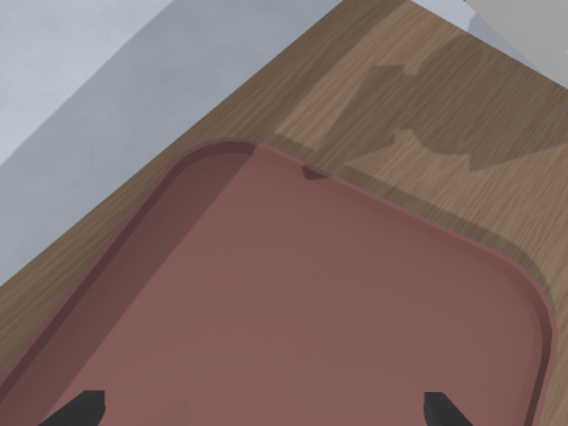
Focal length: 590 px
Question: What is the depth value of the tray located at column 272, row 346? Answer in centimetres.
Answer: The range from the camera to the tray located at column 272, row 346 is 26.4cm.

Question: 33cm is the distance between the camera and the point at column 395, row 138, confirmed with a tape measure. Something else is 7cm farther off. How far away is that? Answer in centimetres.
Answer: That would be 40cm.

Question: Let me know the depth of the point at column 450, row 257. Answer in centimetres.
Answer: The camera sees the point at column 450, row 257 at a depth of 29.2cm.

